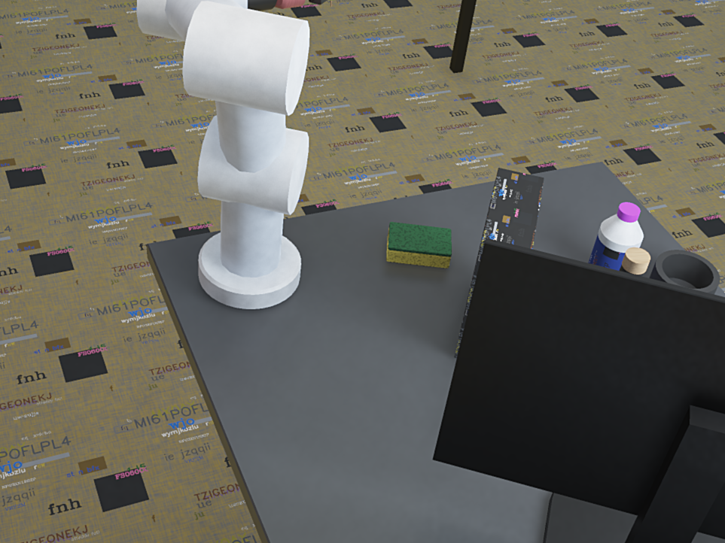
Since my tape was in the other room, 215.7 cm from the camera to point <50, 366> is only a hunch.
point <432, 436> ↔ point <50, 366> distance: 147 cm
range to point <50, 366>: 250.4 cm
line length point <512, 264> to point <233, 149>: 45.7 cm
